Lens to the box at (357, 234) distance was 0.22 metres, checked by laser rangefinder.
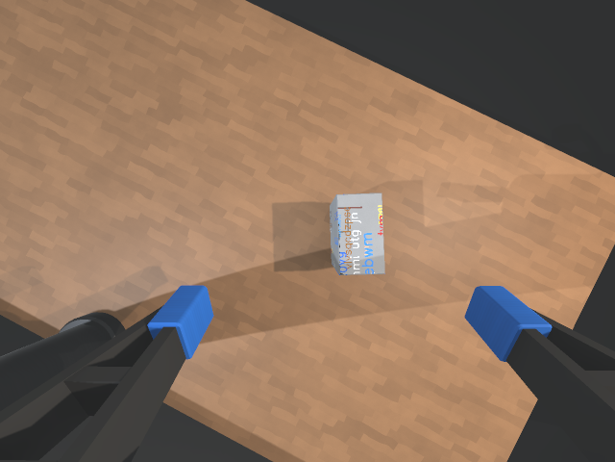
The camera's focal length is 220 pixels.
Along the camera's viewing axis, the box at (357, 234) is 0.22 metres out.
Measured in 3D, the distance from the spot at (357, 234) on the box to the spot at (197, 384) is 0.31 metres.
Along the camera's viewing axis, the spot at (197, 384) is 0.31 metres out.
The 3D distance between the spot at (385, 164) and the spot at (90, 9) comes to 0.49 metres.
